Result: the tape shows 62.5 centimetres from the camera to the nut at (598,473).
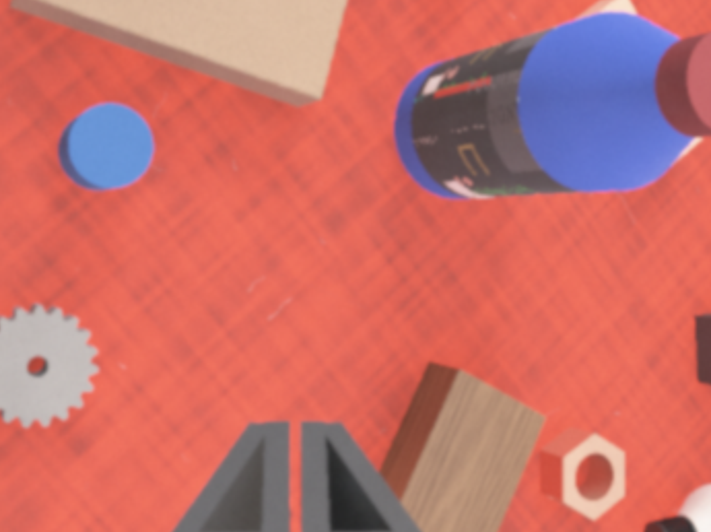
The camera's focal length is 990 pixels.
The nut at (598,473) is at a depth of 62.5 centimetres.
